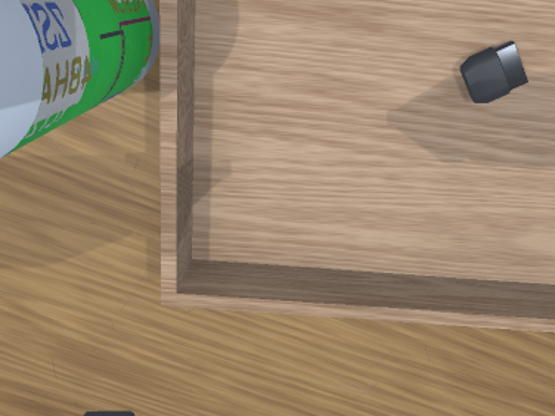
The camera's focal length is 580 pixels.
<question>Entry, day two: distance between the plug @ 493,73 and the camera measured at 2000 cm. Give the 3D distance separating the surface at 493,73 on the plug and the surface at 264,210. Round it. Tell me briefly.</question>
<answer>About 14 cm apart.</answer>
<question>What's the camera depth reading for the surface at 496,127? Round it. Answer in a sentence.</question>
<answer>It's roughly 30 cm from the lens.</answer>
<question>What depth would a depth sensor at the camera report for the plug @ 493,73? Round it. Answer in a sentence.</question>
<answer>I think there's been a mix-up: it looks like 28 cm, not 2000 cm.</answer>
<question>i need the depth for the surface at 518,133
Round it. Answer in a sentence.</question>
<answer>The depth is 30 cm.</answer>
